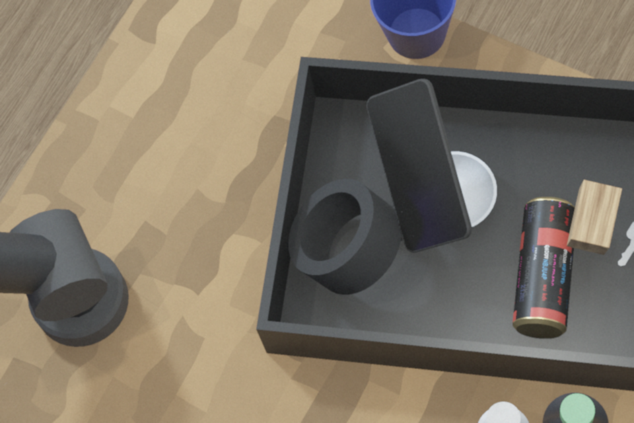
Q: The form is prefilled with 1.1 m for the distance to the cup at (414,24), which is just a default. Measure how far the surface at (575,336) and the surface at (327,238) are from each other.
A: ~0.27 m.
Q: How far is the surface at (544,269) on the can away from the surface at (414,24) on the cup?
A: ~0.34 m.
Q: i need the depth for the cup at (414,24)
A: ~1.77 m.
